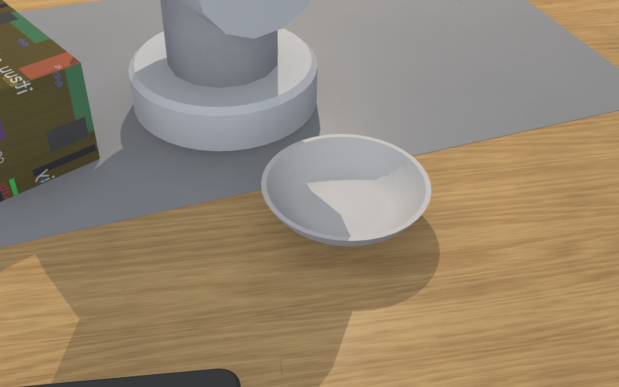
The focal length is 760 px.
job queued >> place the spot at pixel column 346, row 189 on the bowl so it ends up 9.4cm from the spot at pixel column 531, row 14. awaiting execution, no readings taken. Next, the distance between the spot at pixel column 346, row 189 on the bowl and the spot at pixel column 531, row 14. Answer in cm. approx. 30cm
